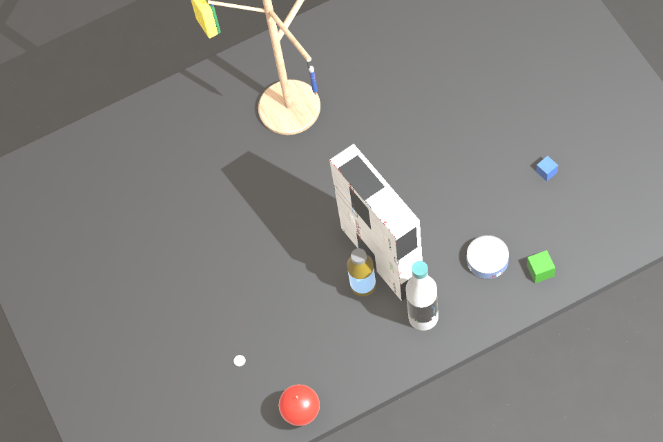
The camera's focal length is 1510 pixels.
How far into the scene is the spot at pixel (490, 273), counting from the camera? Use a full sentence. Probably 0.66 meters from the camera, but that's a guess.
The range from the camera to the spot at pixel (490, 273) is 3.02 meters.
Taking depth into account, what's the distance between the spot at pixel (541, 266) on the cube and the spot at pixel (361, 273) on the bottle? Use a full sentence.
Measured point to point, the spot at pixel (541, 266) on the cube and the spot at pixel (361, 273) on the bottle are 0.36 meters apart.
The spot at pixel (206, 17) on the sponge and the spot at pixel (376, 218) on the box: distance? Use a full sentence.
A straight line from the spot at pixel (206, 17) on the sponge to the spot at pixel (376, 218) on the box would be 0.53 meters long.
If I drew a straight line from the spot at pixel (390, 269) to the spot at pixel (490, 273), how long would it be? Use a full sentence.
A straight line from the spot at pixel (390, 269) to the spot at pixel (490, 273) would be 0.21 meters long.
